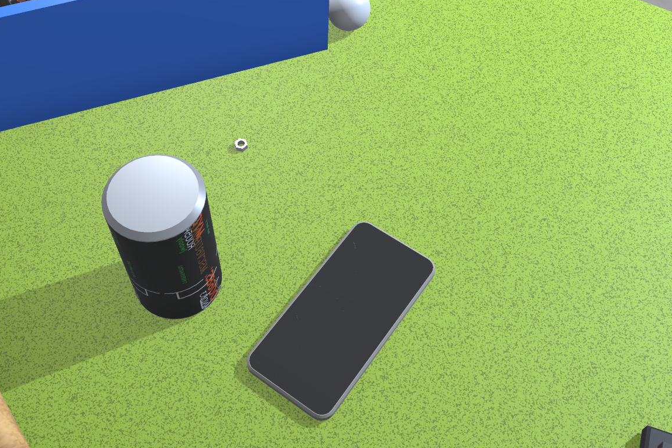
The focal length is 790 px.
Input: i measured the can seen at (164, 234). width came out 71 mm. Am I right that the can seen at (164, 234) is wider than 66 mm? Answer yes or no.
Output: yes
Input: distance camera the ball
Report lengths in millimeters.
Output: approximately 792 mm
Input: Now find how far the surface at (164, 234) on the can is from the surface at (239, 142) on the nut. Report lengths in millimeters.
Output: approximately 226 mm
